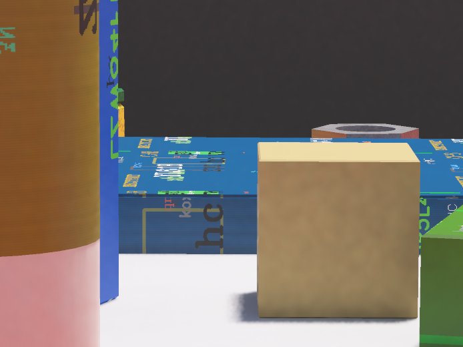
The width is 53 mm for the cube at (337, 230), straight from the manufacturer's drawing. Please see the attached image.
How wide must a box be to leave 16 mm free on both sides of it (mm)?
85 mm
